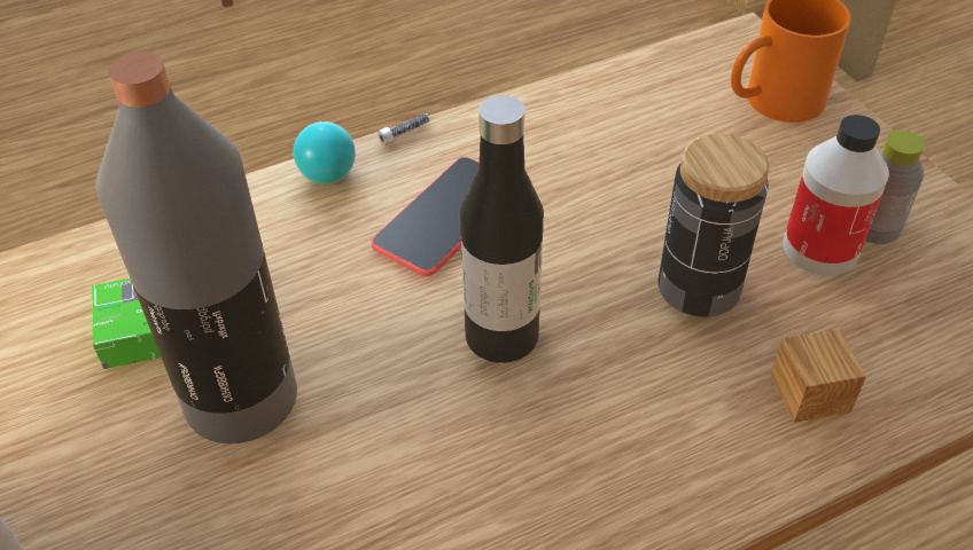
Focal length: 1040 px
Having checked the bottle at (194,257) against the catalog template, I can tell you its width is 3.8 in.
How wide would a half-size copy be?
That would be 1.9 in.
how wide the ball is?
2.4 in
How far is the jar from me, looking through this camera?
That's 34.7 in.
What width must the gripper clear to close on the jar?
3 in wide.
